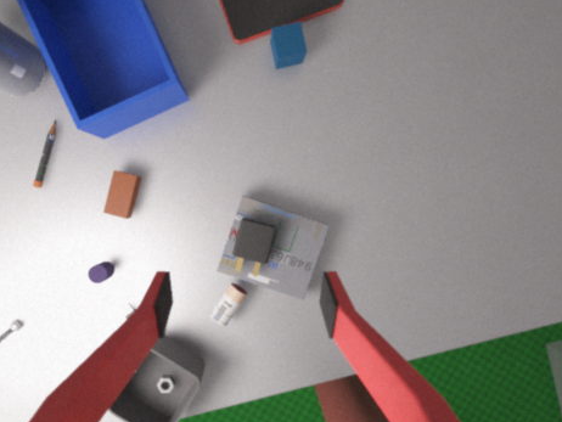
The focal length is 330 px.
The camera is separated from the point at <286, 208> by 45 cm.
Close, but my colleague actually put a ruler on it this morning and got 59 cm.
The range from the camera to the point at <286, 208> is 59 cm.
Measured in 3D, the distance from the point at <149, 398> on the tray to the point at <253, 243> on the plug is 35 cm.
